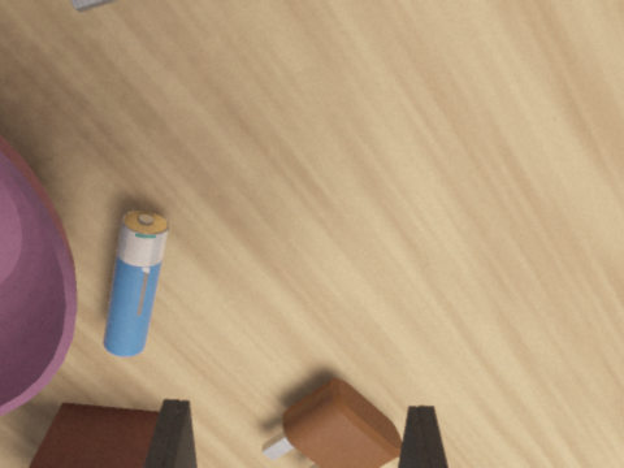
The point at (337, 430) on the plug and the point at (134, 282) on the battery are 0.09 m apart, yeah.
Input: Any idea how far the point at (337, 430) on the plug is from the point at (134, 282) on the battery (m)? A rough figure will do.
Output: 0.09 m
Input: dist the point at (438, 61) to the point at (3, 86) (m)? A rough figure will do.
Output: ~0.13 m
